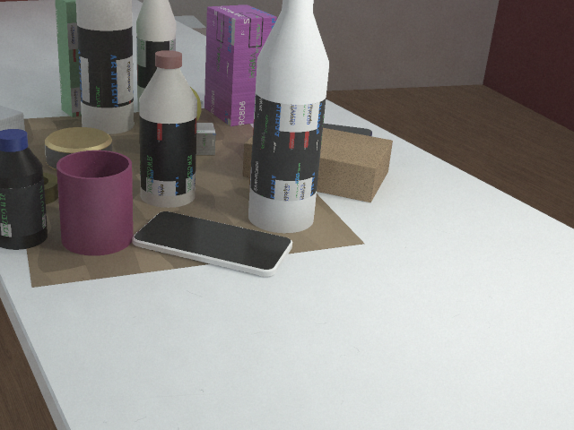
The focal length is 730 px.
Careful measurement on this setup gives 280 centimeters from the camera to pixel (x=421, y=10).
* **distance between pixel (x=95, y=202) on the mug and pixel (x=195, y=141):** 12.3 centimeters.
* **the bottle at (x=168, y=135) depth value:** 59.7 centimeters.
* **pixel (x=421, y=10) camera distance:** 280 centimeters.
